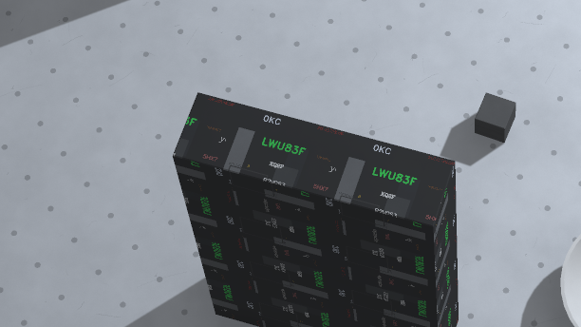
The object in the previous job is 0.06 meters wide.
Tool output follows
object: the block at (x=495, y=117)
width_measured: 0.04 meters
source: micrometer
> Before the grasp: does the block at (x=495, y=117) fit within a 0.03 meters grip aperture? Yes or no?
No.
